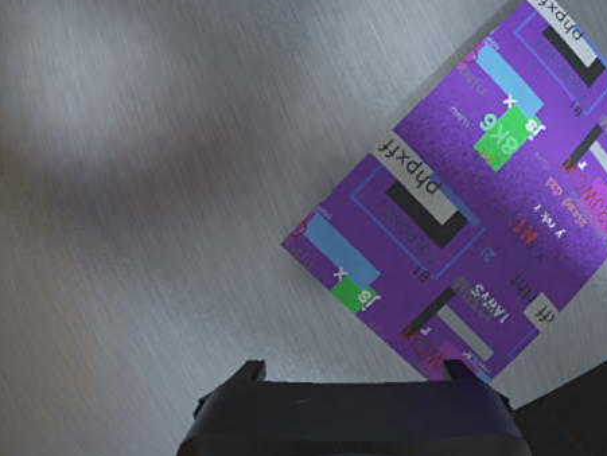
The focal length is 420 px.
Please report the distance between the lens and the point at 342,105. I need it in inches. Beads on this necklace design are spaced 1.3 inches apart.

~9.8 inches

